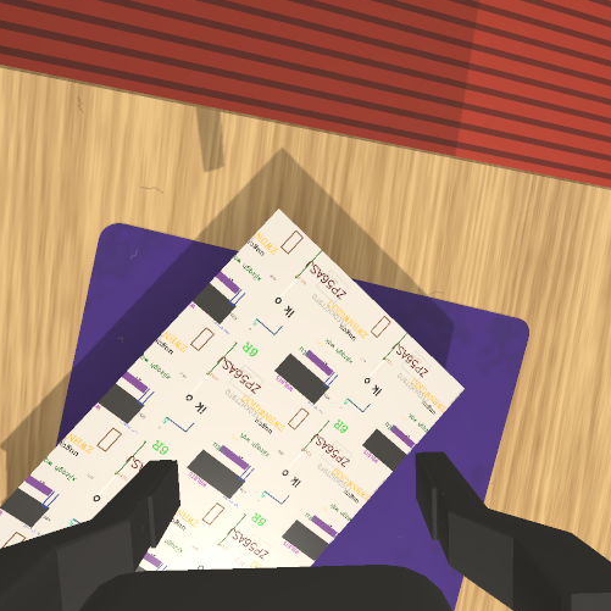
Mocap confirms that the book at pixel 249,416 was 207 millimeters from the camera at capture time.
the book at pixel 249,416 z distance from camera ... 207 millimeters
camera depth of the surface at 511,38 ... 1149 millimeters
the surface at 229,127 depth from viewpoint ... 210 millimeters
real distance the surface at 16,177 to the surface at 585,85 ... 1565 millimeters
